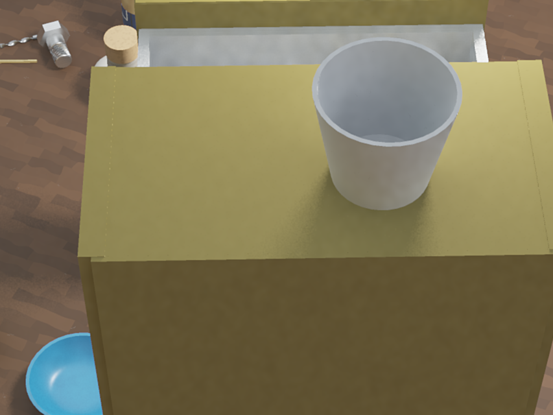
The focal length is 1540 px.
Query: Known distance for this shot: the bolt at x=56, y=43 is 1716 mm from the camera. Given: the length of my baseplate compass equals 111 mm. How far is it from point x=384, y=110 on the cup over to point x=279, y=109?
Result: approx. 75 mm
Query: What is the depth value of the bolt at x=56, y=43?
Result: 1716 mm
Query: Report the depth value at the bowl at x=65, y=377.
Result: approx. 1464 mm
